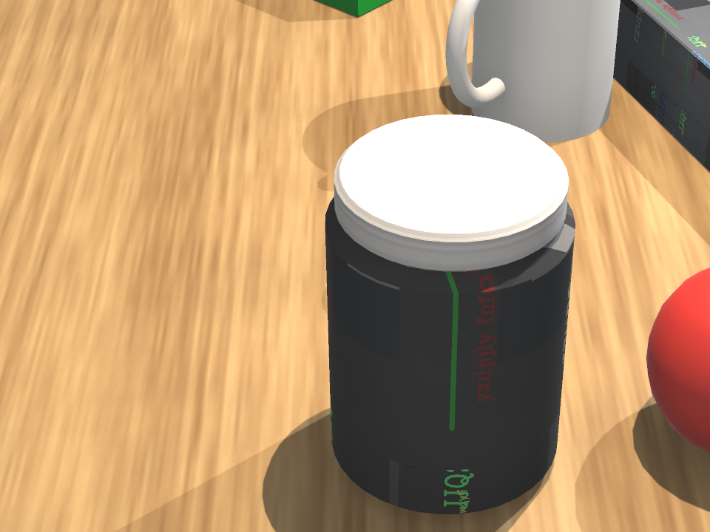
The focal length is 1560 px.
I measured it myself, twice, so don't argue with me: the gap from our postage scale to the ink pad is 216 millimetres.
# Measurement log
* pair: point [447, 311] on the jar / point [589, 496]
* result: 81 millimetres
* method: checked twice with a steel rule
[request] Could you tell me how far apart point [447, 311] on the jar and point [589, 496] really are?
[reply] 81 millimetres
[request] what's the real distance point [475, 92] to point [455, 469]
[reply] 186 millimetres
